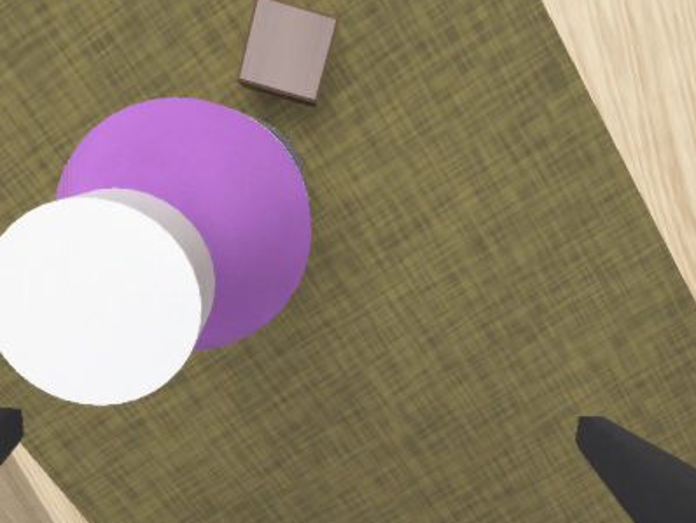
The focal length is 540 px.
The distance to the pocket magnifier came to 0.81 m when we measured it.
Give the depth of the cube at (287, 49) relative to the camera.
about 0.222 m

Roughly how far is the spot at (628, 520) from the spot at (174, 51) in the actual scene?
about 0.36 m

